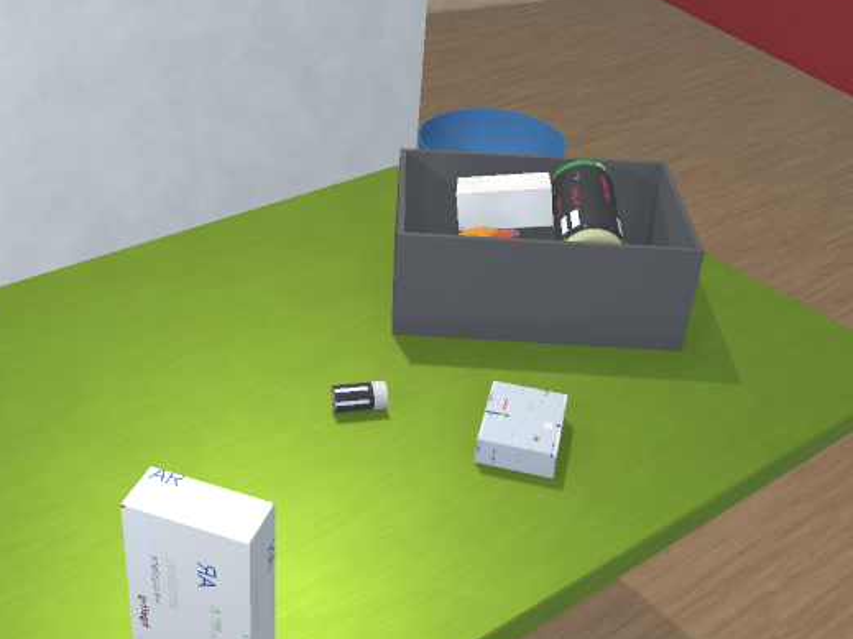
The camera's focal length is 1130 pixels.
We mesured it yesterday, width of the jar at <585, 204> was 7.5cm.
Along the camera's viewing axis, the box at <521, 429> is 114.5cm out.
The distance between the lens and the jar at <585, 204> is 133.1cm.
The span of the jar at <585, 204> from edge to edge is 7.5cm.
